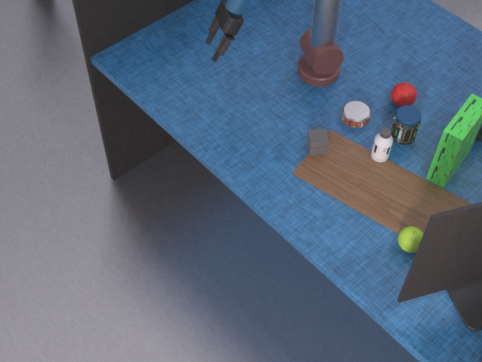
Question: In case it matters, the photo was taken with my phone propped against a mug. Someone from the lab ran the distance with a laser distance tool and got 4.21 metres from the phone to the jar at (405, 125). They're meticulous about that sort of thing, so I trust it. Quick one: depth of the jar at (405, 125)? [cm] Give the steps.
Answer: Depth = 421.0 cm, as given
There's nothing to calculate: the depth is 421.0 cm.
